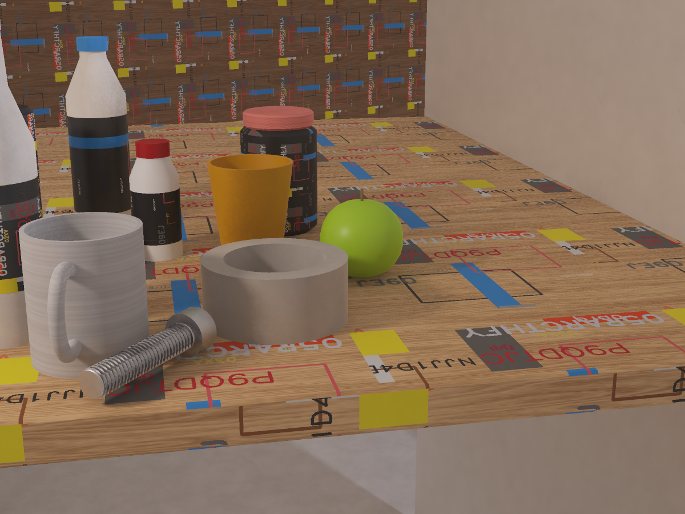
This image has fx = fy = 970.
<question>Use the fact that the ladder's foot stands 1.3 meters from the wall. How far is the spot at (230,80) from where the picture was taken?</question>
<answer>approximately 4.87 meters</answer>
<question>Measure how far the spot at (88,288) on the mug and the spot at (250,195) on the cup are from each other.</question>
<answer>approximately 0.25 meters</answer>
